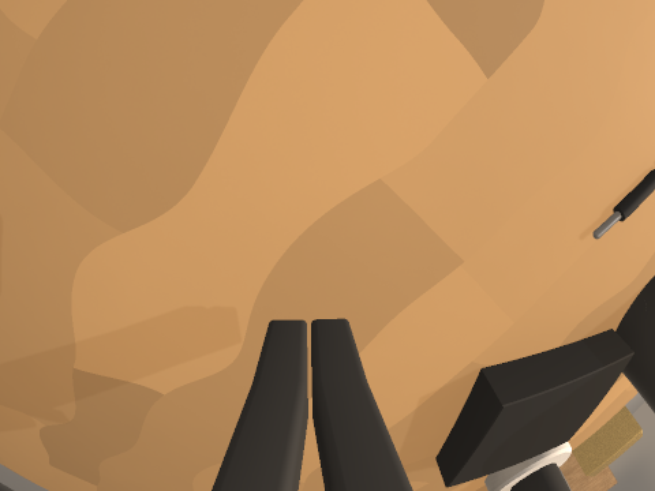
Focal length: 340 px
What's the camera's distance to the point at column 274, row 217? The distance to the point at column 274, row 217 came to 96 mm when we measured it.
96 mm
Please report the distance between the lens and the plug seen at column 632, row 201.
roughly 106 mm
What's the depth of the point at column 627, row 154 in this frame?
roughly 102 mm
